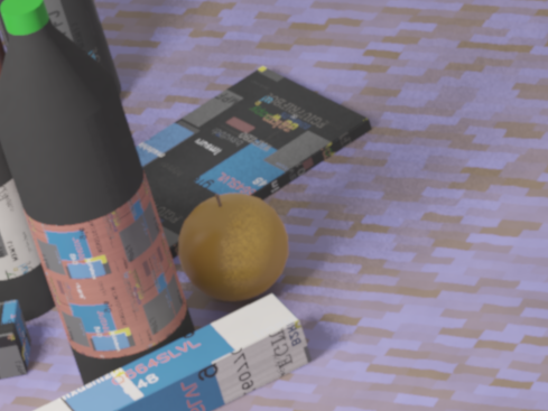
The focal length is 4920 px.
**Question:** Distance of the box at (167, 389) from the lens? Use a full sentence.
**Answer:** The range from the camera to the box at (167, 389) is 3.41 m.

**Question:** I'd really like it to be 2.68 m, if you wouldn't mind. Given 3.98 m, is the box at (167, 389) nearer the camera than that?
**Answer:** yes

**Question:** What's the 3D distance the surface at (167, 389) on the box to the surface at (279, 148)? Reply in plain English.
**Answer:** Straight-line distance, the surface at (167, 389) on the box to the surface at (279, 148): 0.32 m.

